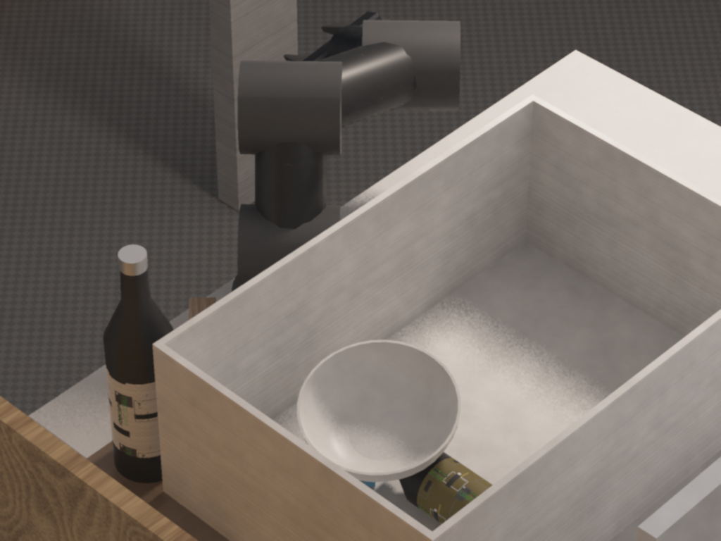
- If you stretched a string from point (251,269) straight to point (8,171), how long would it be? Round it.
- 1.6 metres
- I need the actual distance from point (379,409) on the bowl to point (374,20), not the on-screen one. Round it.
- 0.5 metres
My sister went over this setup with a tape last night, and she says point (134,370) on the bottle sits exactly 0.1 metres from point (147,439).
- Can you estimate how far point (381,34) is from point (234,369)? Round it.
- 0.5 metres
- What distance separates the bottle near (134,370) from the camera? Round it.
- 2.7 metres
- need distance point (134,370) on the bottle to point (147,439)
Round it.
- 0.1 metres
